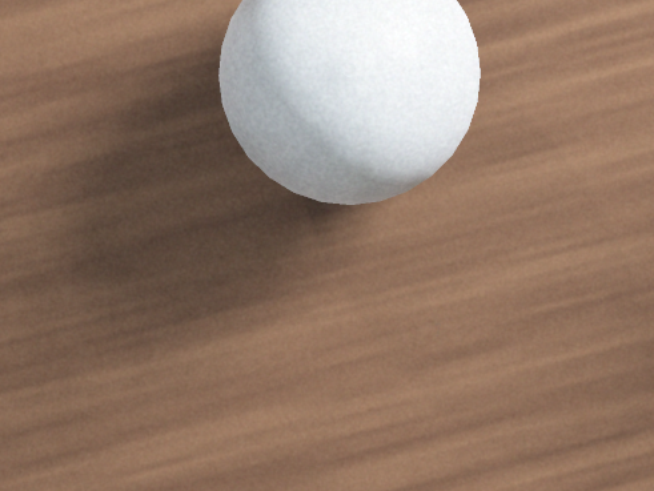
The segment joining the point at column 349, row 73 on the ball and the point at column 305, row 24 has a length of 0.4in.
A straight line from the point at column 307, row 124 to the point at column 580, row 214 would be 2.3in long.
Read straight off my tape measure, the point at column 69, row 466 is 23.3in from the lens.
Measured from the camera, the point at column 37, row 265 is 23.3in away.
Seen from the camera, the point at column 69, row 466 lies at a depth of 23.3in.
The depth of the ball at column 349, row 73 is 21.7in.
